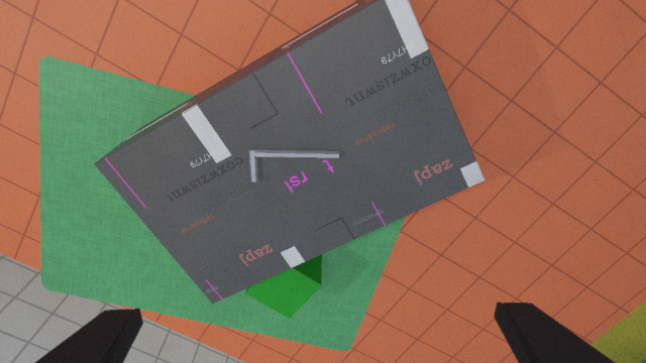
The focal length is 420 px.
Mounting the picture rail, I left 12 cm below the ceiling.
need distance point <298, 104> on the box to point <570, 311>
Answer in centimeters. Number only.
36.6
